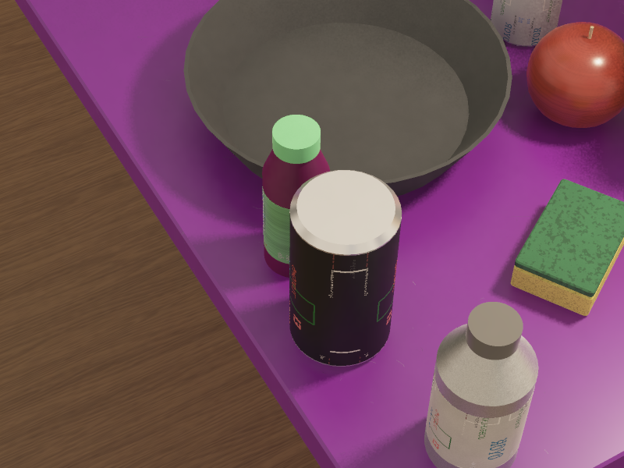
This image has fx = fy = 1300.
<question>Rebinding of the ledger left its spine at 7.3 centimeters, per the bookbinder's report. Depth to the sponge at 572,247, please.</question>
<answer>Around 87 centimeters.</answer>
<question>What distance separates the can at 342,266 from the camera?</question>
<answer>Approximately 75.5 centimeters.</answer>
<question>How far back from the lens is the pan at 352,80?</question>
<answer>It's about 100.4 centimeters away.</answer>
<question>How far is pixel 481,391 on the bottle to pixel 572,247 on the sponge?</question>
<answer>About 18.8 centimeters.</answer>
